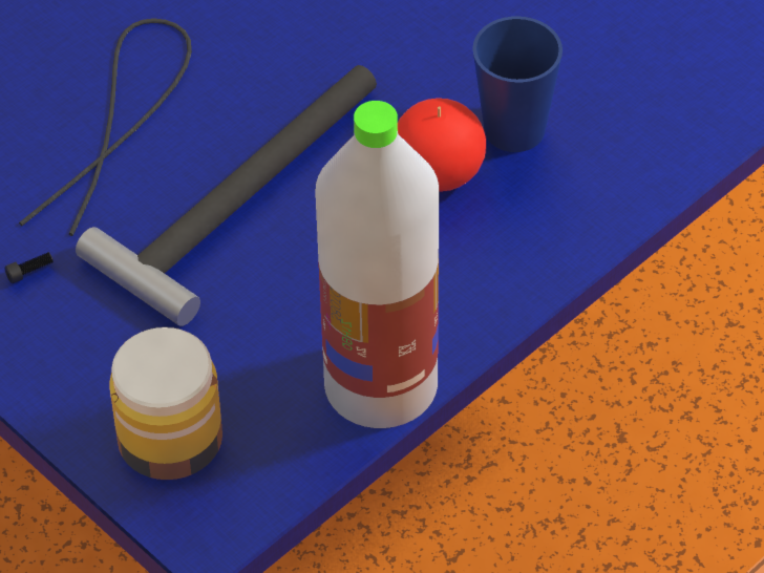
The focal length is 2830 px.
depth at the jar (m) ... 2.06
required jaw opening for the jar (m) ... 0.08
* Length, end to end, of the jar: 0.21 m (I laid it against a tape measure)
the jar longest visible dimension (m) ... 0.21
